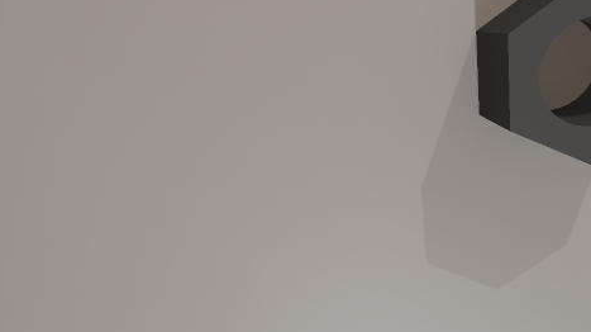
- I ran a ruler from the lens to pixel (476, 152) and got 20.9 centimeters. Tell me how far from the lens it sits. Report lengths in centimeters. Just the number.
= 20.9
